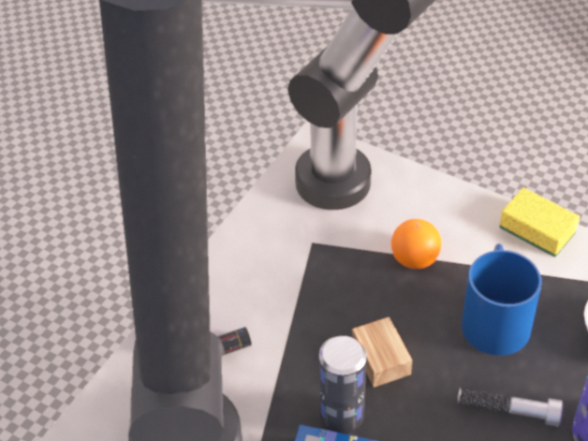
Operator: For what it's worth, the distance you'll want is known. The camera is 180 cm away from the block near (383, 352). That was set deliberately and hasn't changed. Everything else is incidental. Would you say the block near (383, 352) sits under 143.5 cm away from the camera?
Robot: no
